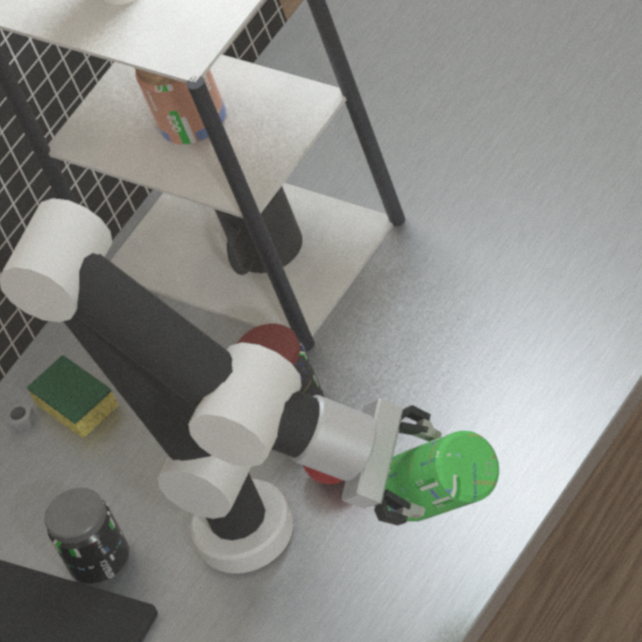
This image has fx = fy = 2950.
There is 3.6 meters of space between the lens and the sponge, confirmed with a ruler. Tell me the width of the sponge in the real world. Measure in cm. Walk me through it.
Distance from the camera ~ 360.0 cm (your figure)
Edge pixels: (56, 419), (89, 373)
Size in the image = sqrt((89 - 56)**2 + (419 - 373)**2) = 57 px
Actual size = distance from the camera * size in the image / focal length = 360.0 * 57 / 2950 = 7.0 cm
